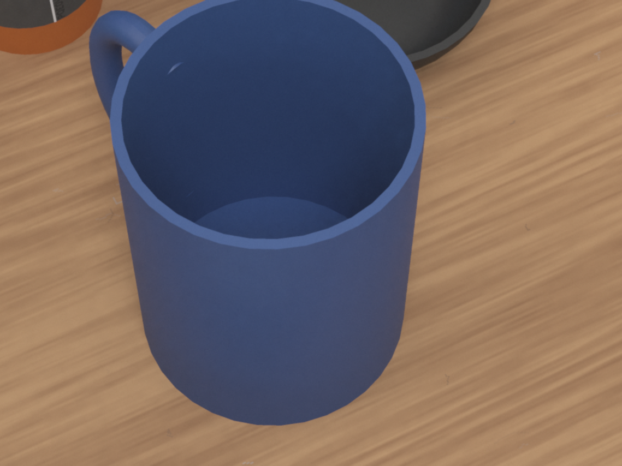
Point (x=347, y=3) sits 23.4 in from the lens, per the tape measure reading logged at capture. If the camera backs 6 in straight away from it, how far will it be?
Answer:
29.4 in
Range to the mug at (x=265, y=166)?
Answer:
21.1 in
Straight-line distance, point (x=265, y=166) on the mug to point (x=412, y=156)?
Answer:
4.3 in
